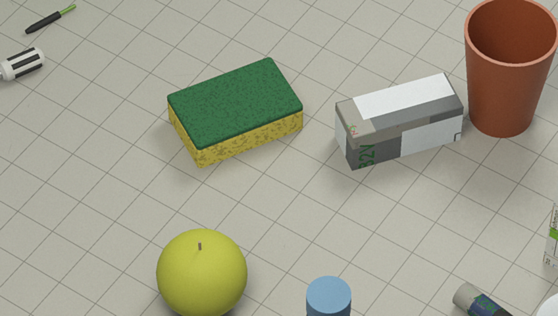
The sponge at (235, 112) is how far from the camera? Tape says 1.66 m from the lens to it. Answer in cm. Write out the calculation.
Distance from the camera = 166.0 cm (as stated)
So the depth is 166.0 cm.
